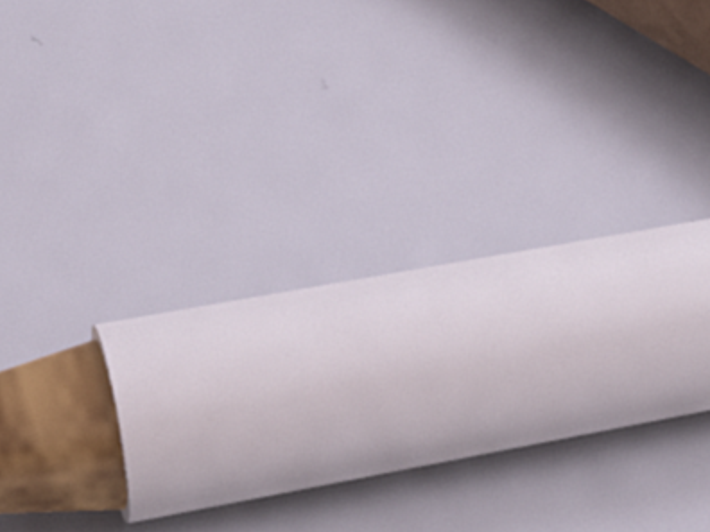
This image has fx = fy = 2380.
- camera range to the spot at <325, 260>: 26.5 centimetres
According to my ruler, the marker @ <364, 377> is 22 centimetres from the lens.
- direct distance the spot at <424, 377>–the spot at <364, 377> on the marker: 0.6 centimetres
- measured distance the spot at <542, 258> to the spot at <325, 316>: 2.3 centimetres
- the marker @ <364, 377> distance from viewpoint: 22 centimetres
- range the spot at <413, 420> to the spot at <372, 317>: 1 centimetre
